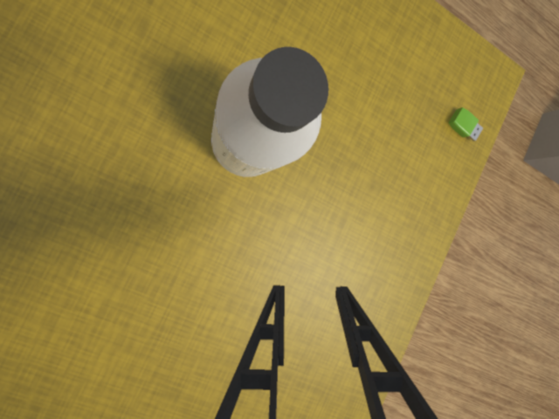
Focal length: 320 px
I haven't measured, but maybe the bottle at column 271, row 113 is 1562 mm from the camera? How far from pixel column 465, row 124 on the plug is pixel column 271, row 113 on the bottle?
Approximately 233 mm
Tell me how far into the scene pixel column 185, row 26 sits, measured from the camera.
Approximately 233 mm
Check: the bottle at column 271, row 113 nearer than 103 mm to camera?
No
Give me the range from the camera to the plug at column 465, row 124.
Approximately 281 mm
